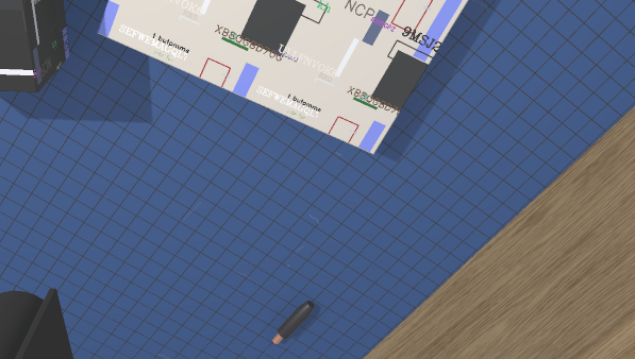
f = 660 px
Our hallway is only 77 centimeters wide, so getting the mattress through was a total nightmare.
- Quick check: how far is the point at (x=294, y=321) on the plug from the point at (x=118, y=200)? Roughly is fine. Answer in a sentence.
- In the real scene, the point at (x=294, y=321) on the plug and the point at (x=118, y=200) are separated by 16 centimeters, point to point.
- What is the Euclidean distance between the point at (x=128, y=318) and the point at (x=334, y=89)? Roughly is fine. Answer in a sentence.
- As the crow flies, the point at (x=128, y=318) to the point at (x=334, y=89) is 25 centimeters.
